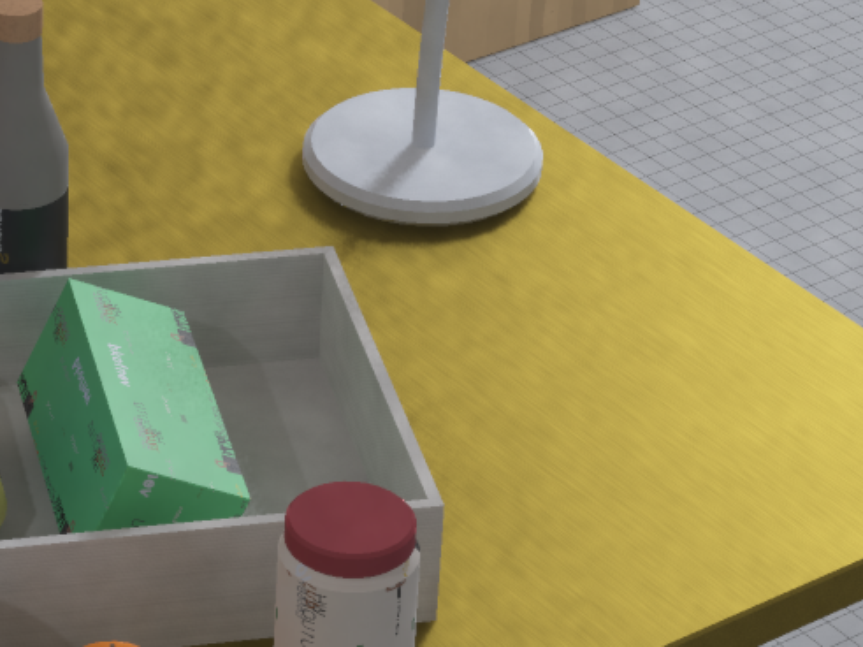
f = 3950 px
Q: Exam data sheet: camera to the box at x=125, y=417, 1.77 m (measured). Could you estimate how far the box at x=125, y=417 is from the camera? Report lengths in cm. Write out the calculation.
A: Distance from the camera = 177.0 cm (your figure)
So the depth is 177.0 cm.
